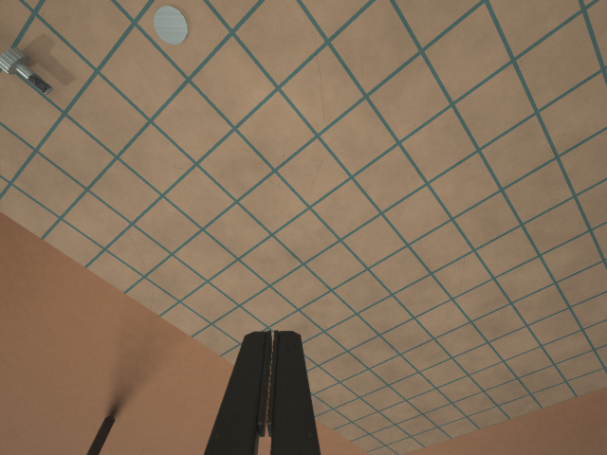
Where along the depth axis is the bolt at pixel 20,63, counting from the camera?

246 mm.

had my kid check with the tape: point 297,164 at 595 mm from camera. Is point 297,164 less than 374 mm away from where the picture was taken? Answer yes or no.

No.

